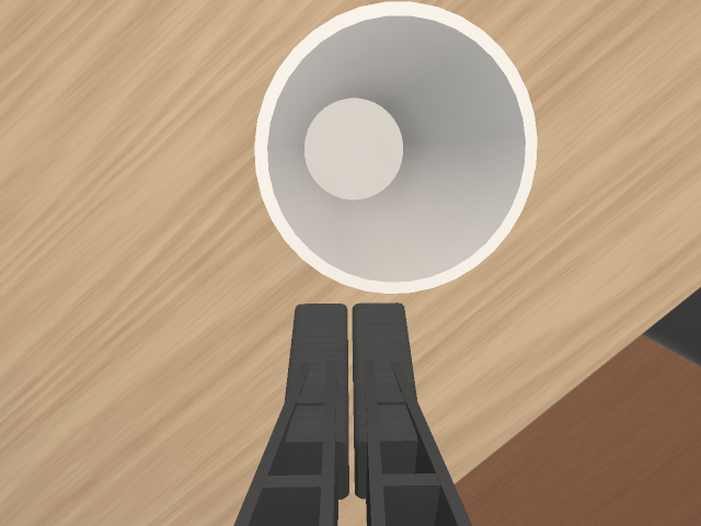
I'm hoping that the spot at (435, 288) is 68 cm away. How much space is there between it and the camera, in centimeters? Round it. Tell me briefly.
Depth: 25 cm.
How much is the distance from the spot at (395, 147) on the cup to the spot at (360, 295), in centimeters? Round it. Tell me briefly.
7 cm or so.
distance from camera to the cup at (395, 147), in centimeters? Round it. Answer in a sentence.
The camera is 24 cm from the cup at (395, 147).
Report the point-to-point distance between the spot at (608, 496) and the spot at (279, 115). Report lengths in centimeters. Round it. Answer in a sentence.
The distance is about 139 cm.
